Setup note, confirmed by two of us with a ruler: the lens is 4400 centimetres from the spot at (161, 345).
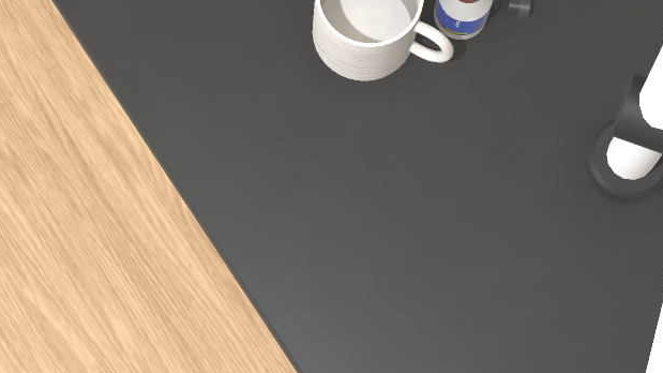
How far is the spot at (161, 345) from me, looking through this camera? About 298 centimetres, going by the photo. Is 4400 centimetres a typo?
